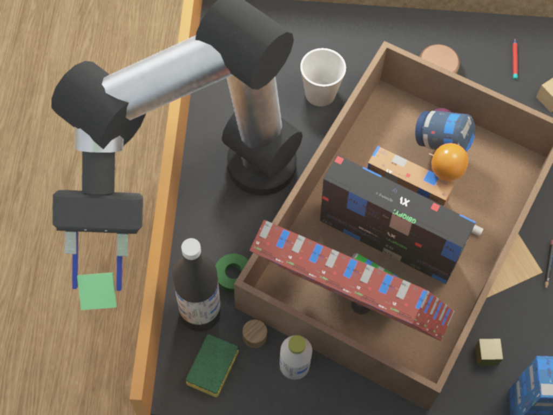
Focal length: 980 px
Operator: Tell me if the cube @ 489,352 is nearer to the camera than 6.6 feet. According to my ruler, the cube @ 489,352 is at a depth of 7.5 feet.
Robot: no
